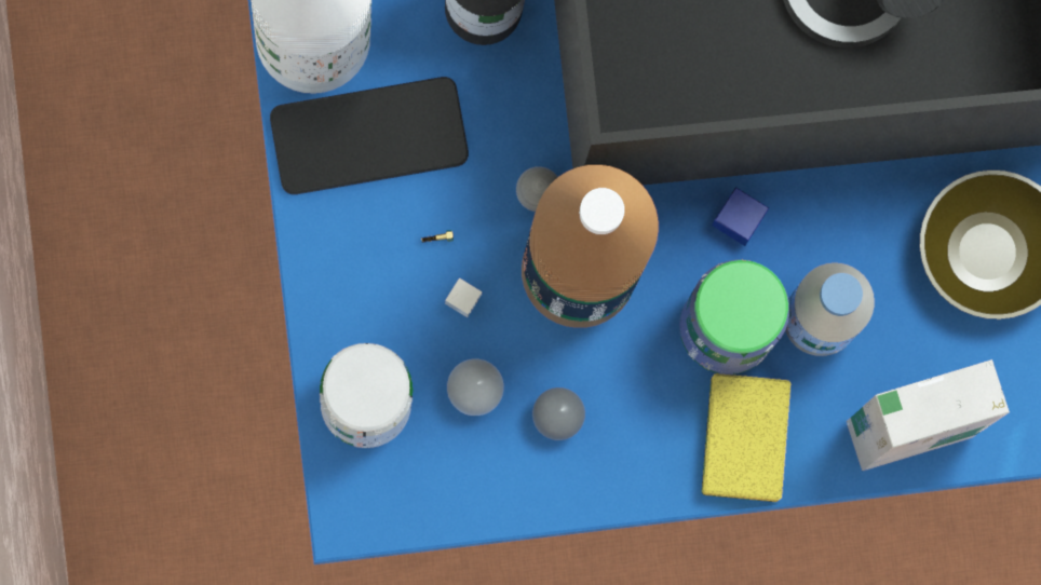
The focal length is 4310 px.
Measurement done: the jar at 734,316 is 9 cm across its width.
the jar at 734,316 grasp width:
9 cm
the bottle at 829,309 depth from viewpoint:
399 cm
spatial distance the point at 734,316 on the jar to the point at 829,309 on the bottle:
9 cm
